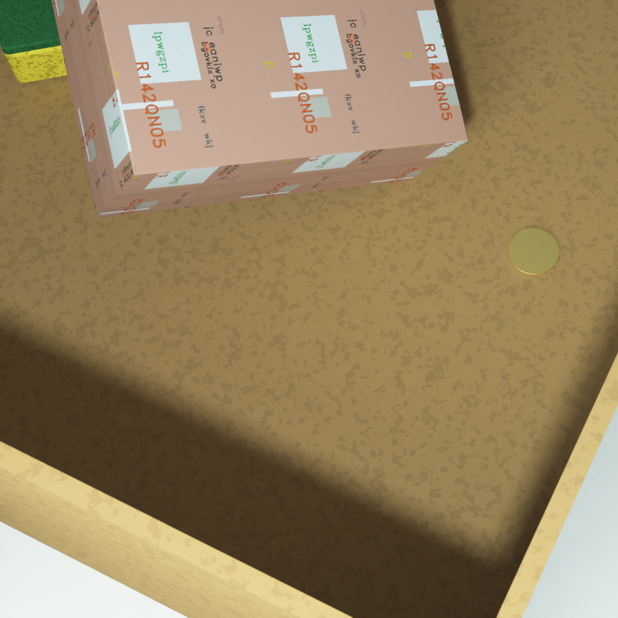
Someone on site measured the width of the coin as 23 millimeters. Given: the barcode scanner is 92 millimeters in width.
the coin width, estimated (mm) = 23
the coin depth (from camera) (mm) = 591
